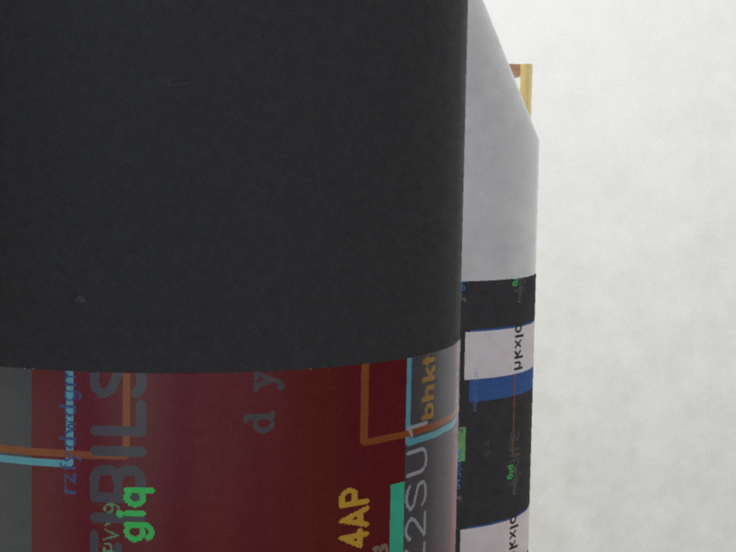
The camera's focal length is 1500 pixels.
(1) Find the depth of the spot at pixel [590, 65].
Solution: Approx. 240.6 centimetres
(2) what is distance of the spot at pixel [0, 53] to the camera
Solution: Approx. 18.6 centimetres
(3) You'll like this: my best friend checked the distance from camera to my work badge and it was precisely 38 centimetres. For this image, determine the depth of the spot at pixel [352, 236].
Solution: Approx. 19.5 centimetres
